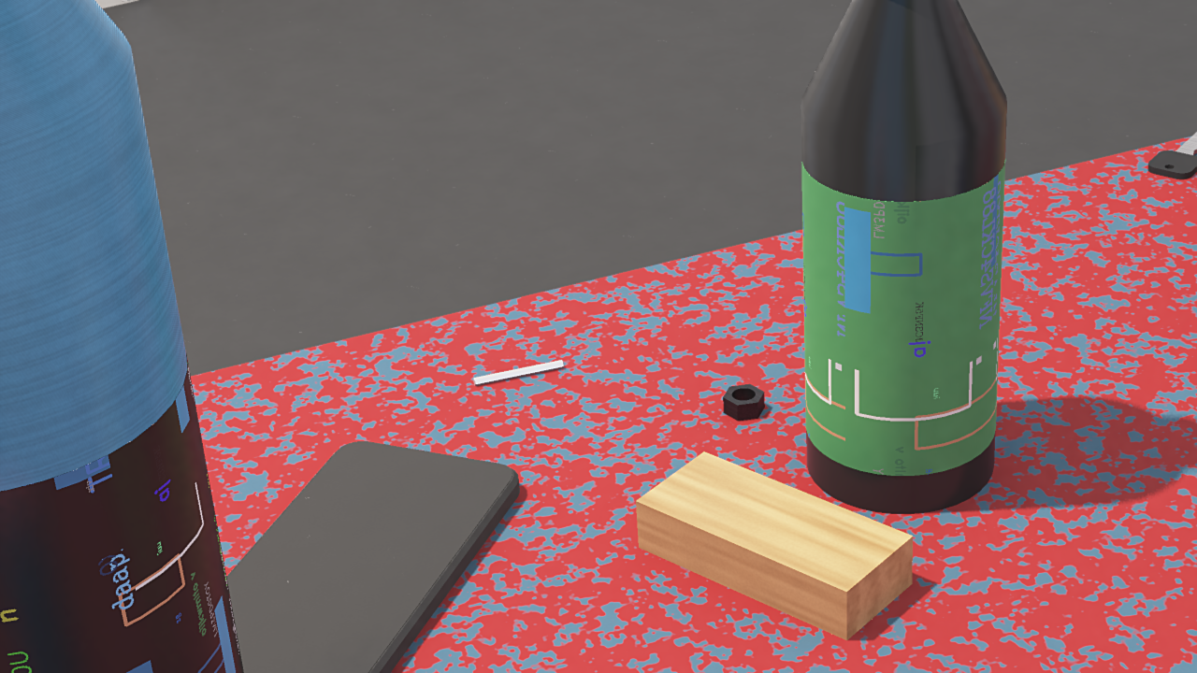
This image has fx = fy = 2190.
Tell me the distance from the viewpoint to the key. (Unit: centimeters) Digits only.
91

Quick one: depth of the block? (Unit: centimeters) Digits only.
66.7

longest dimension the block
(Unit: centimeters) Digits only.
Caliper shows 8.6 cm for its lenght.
8.6

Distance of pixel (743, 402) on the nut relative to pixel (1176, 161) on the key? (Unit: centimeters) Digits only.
26.1

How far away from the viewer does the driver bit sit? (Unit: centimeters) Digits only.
79.7

